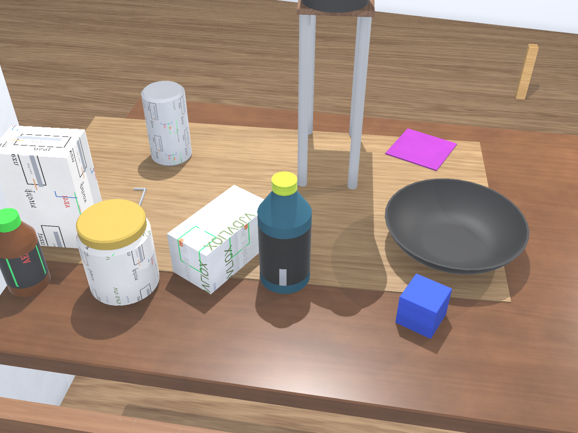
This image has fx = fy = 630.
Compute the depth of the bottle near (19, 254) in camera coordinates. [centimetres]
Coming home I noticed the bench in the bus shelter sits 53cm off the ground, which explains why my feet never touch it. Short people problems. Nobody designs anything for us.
76.4

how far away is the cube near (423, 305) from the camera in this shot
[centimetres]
73.3

